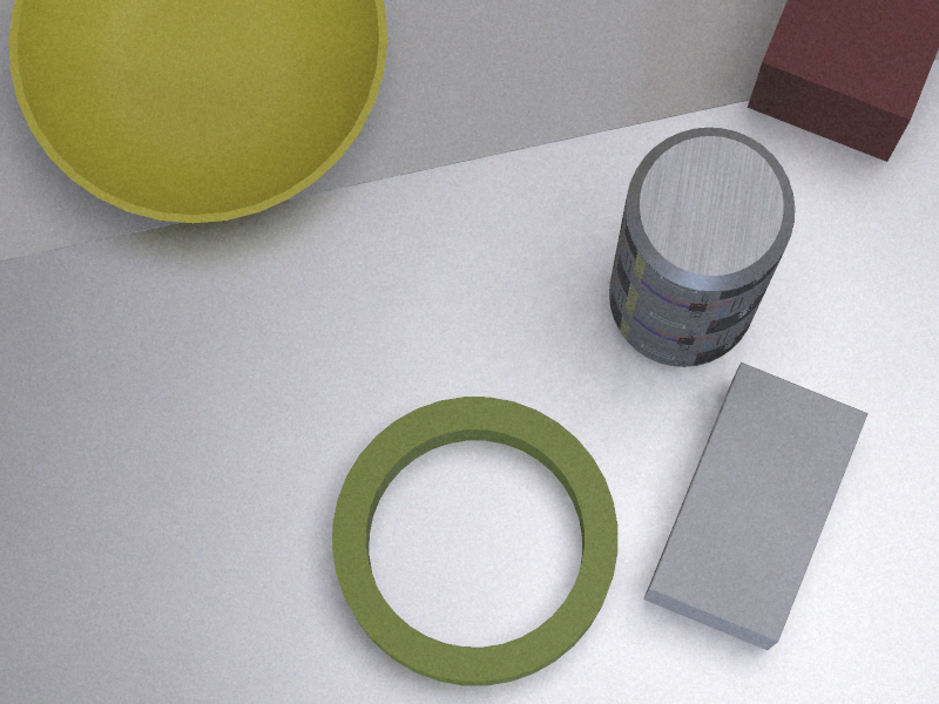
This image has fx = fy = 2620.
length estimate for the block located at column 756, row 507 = 89 mm
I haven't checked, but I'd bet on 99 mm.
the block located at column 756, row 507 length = 89 mm
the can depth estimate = 813 mm
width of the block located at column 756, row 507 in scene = 47 mm
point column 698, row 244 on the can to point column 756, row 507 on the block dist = 122 mm
